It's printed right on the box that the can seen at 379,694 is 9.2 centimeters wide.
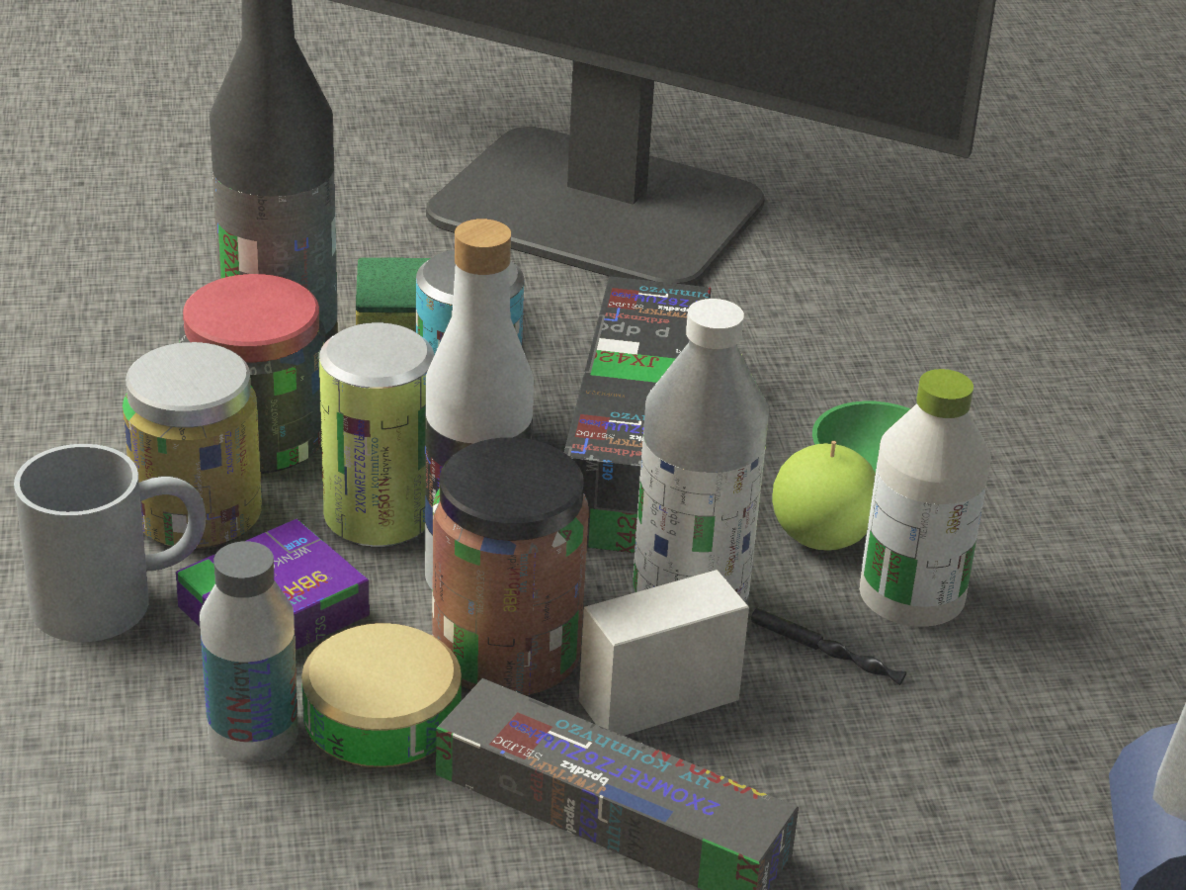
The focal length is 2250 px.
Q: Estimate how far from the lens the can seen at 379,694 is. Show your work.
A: Physical size = 9.2 cm (given)
Edges: (302, 695), (460, 695)
Apparent size = 460 - 302 = 158 px
Distance from the camera = focal length * physical size / apparent size = 2250 * 9.2 / 158 = 131.0 cm
